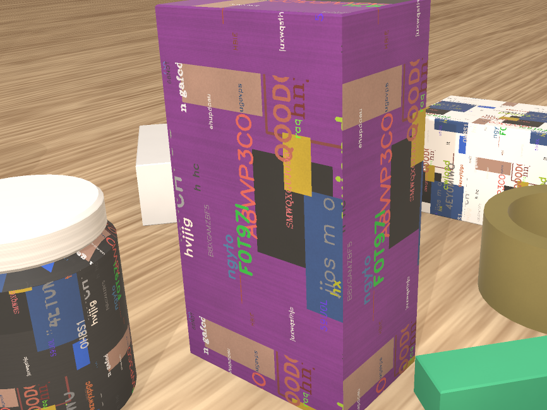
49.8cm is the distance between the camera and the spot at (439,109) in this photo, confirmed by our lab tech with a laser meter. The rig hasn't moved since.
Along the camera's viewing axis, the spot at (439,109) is 49.8cm out.
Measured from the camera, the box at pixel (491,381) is 28.5cm away.
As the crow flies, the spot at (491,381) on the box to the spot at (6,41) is 143.2cm.
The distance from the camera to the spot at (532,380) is 28.7cm.
